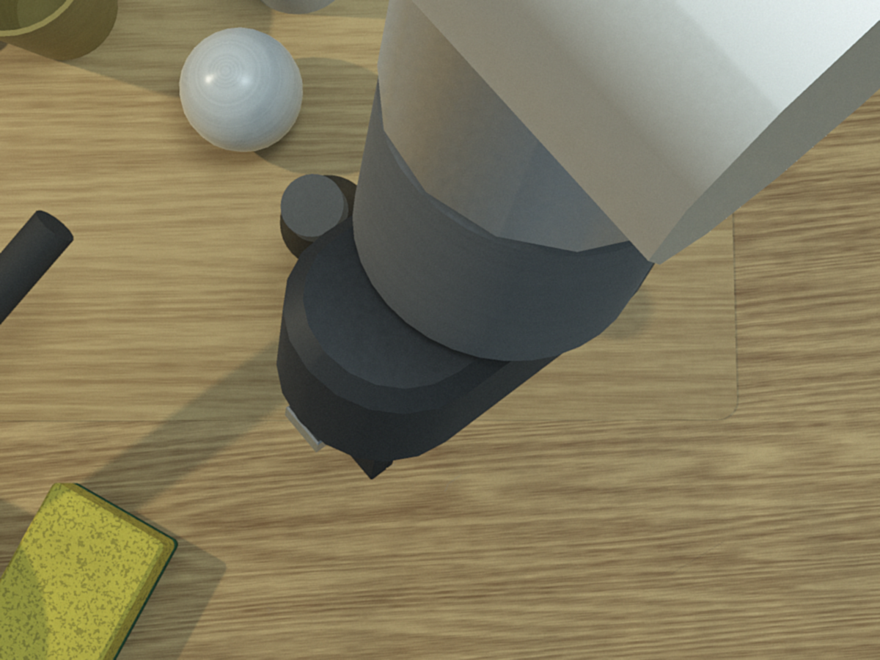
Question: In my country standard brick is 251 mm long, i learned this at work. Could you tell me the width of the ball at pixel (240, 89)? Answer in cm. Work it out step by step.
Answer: Depth ≈ 66.9 cm
Opposite edges: (197, 45), (285, 134)
Apparent size = √((285 - 197)² + (134 - 45)²) = 125 px
Focal length ≈ 1250 px
True size = depth × apparent size / focal length = 66.9 × 125 / 1250 = 6.7 cm
